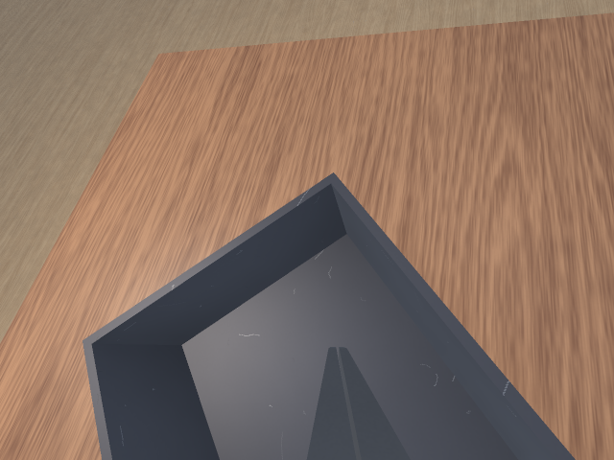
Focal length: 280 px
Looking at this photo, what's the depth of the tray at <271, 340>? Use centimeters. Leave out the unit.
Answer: 12.5
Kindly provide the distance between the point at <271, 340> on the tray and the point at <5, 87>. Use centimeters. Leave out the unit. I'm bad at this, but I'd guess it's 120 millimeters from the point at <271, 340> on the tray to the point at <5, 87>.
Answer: 287.2
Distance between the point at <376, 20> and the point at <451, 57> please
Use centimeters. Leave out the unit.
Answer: 140.5
